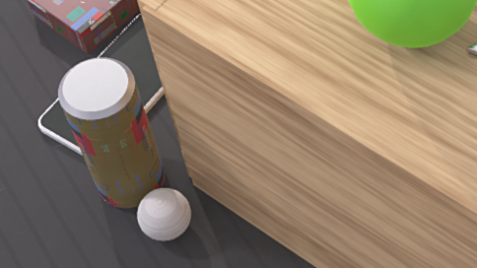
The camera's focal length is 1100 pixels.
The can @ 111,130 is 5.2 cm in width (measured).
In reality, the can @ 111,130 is 5.2 cm wide.
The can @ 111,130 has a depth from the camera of 77.5 cm.
